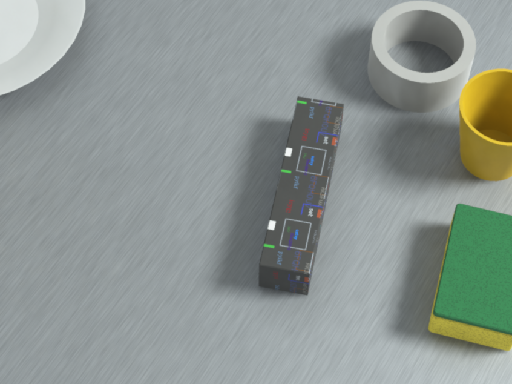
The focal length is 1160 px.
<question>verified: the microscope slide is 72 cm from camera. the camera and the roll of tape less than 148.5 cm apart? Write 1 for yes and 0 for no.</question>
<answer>1</answer>
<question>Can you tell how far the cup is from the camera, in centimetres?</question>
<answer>108.9 cm</answer>
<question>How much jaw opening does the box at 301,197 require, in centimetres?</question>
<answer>4.5 cm</answer>
